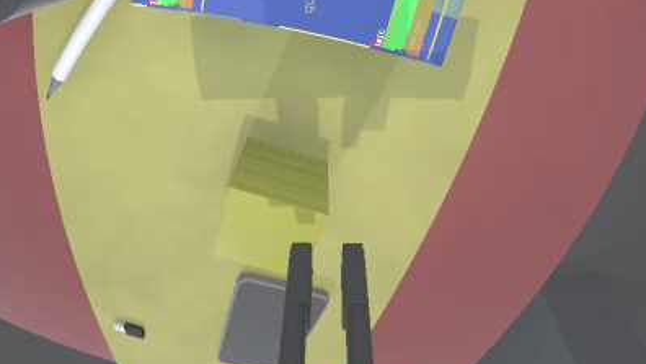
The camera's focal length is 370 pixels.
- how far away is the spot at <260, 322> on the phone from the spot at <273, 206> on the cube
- It's about 15.8 cm.
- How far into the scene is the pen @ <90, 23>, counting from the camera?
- 14.4 cm, roughly.
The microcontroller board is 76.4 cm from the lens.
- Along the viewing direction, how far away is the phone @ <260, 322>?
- The depth is 27.8 cm.
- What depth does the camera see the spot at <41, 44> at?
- Roughly 15.6 cm.
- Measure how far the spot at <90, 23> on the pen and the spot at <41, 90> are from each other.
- They're about 6.7 cm apart.
